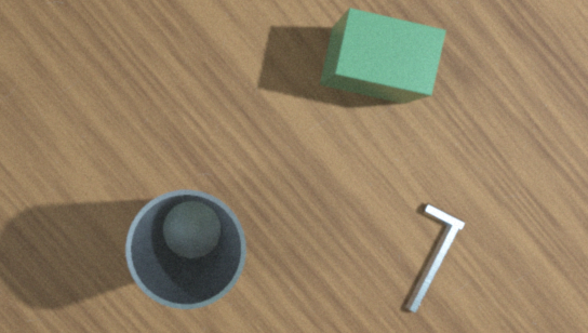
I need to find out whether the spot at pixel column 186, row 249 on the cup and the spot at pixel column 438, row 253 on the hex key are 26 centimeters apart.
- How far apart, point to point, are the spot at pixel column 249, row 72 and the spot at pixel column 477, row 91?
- Straight-line distance, the spot at pixel column 249, row 72 to the spot at pixel column 477, row 91: 18.2 centimeters.
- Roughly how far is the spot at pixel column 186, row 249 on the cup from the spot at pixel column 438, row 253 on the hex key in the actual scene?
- A straight line from the spot at pixel column 186, row 249 on the cup to the spot at pixel column 438, row 253 on the hex key would be 19.9 centimeters long.
